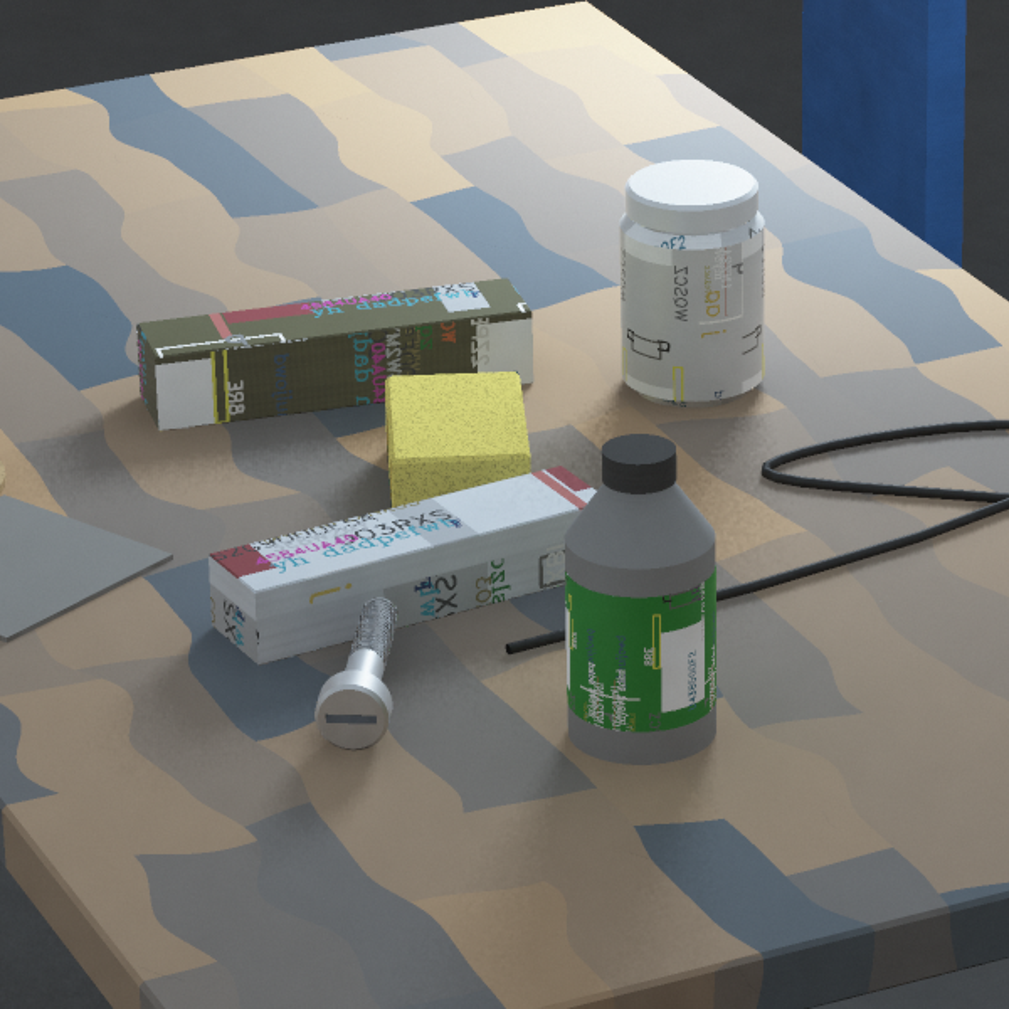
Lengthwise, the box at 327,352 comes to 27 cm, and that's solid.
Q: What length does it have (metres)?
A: 0.27
